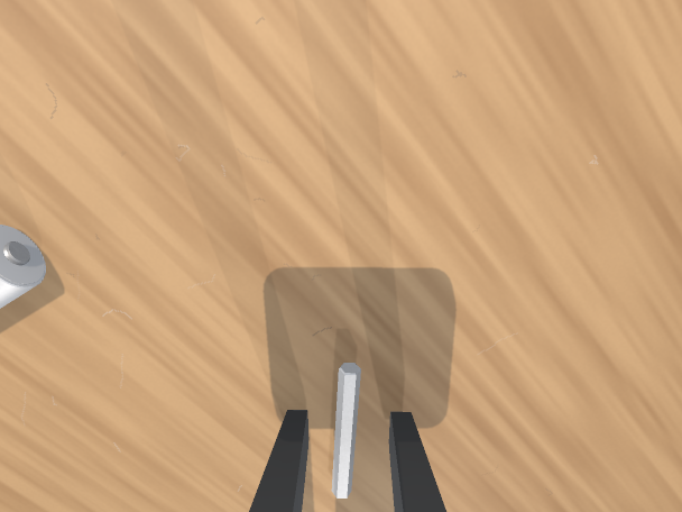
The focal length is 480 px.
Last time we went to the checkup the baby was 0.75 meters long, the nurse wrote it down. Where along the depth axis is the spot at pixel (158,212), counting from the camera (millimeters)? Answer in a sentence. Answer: In camera coordinates, the spot at pixel (158,212) has a depth of 99 millimeters.
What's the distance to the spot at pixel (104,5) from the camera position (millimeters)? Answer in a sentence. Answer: The camera sees the spot at pixel (104,5) at a depth of 83 millimeters.
